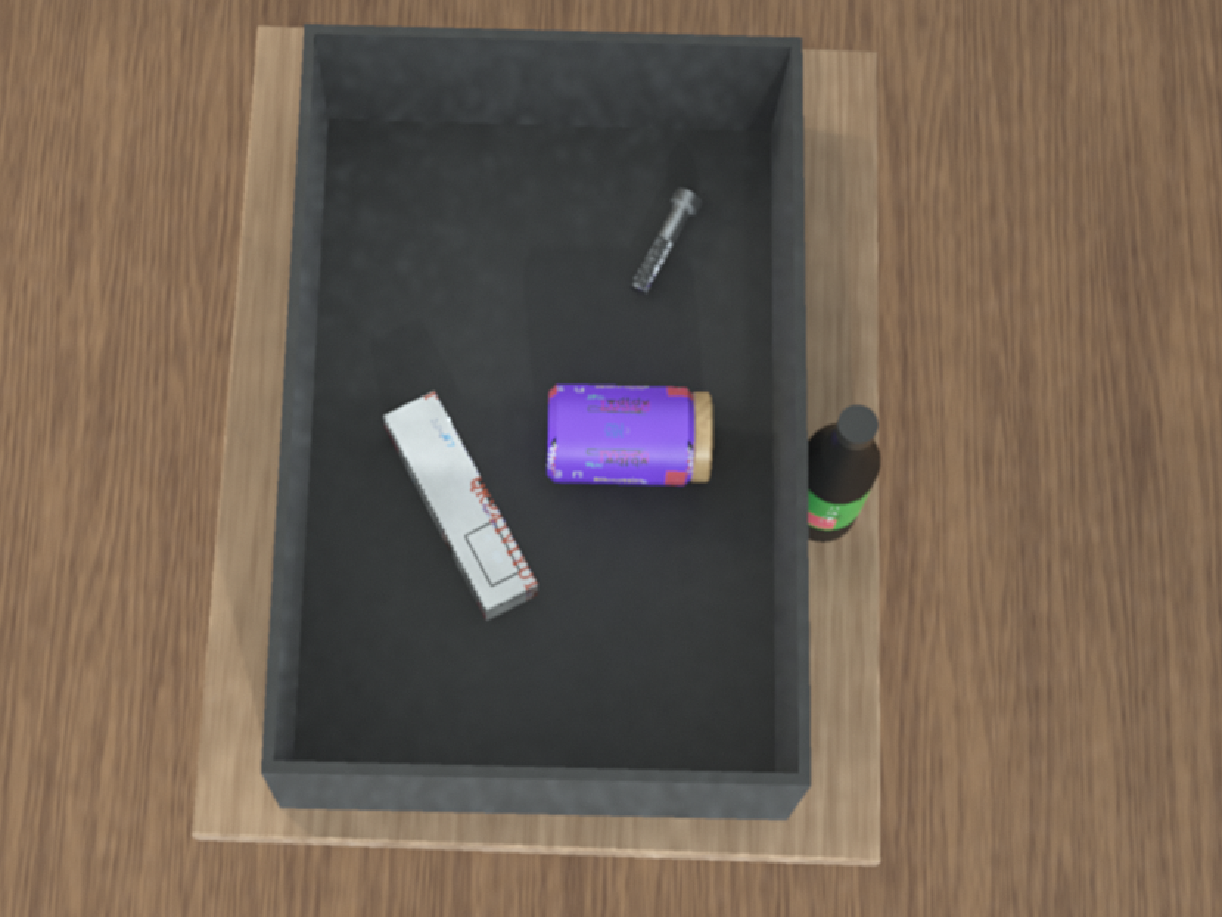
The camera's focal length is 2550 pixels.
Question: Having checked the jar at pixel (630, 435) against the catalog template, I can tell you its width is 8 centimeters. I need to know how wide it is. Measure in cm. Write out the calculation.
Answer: Real span = 8.0 cm (your figure)
There's nothing to calculate: the width is 8.0 cm.
